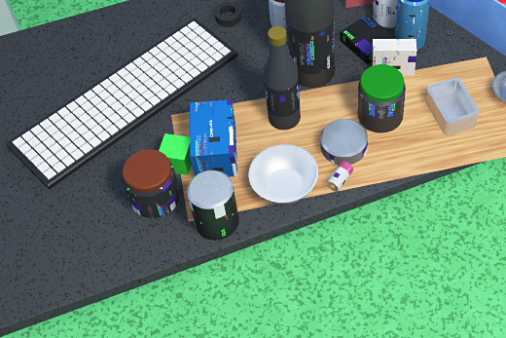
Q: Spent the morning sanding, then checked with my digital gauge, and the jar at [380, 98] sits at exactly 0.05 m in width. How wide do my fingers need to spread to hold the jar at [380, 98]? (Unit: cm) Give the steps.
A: Physical size ~ 5.0 cm (your figure)
There's nothing to calculate: the width is 5.0 cm.
